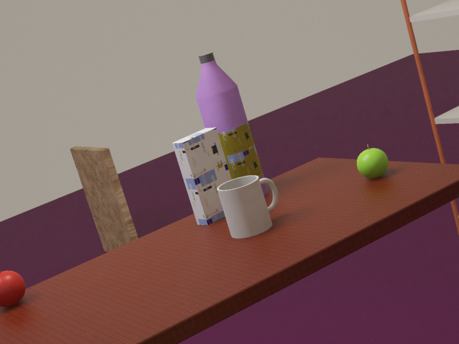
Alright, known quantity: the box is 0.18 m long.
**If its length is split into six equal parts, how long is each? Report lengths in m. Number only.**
0.03

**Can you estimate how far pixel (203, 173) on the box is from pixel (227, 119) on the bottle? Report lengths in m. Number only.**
0.13

